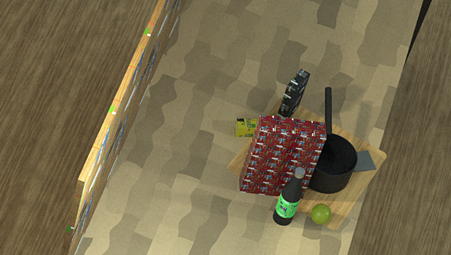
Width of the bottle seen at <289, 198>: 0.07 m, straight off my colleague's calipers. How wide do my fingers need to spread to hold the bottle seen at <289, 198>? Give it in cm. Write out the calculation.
Actual span = 7.0 cm (given)
Answer: 7.0 cm
